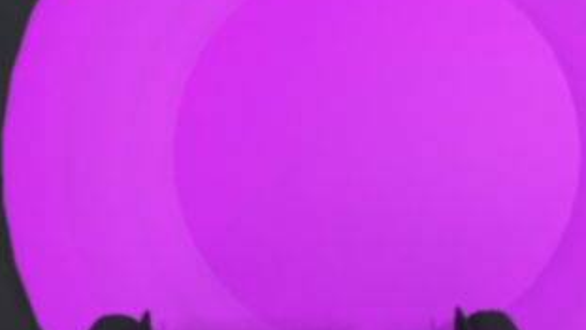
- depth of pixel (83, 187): 17.9 centimeters
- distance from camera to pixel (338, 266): 17.6 centimeters
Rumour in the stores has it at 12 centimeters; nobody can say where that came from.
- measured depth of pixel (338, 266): 17.6 centimeters
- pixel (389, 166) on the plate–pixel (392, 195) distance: 0.8 centimeters
